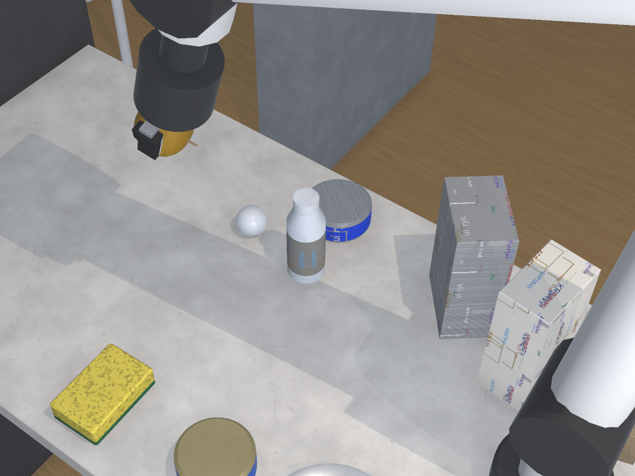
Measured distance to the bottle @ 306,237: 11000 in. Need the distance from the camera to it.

I think there's been a mix-up: it looks like 44.5 in, not 11000 in.

